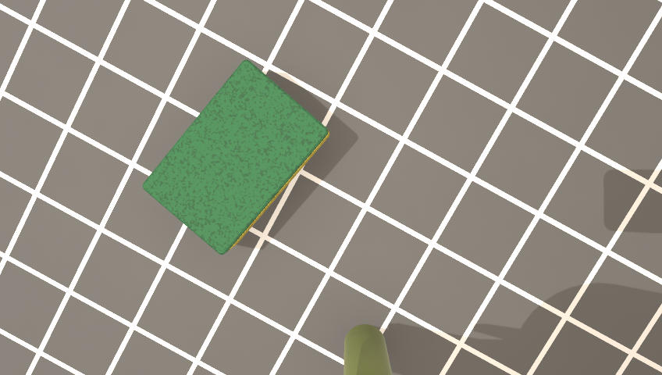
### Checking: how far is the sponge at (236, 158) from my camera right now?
Approximately 7.8 inches.

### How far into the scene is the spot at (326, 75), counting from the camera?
That's 8.6 inches.

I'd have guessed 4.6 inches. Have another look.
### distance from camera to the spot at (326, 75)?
Maybe 8.6 inches.

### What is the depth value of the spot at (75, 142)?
8.9 inches.

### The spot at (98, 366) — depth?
About 9.3 inches from the camera.

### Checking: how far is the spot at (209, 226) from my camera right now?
Around 7.9 inches.

